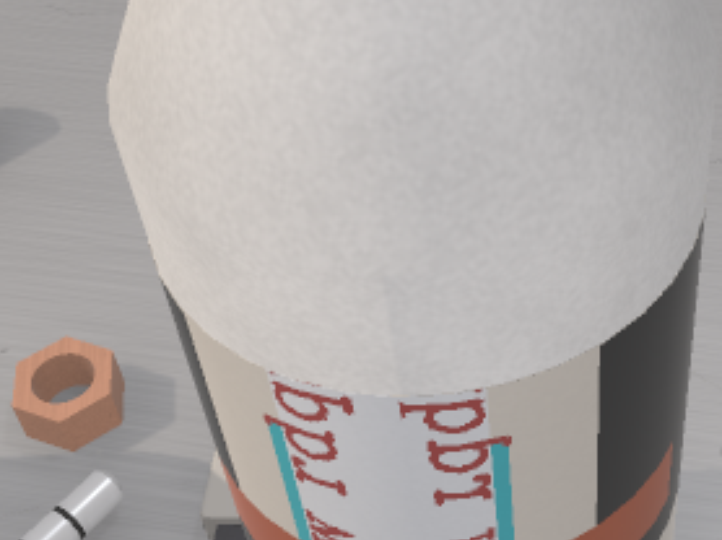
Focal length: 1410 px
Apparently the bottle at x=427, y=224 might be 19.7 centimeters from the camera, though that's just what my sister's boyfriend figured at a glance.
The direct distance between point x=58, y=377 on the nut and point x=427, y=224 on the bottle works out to 14.9 centimeters.
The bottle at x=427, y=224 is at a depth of 10.7 centimeters.
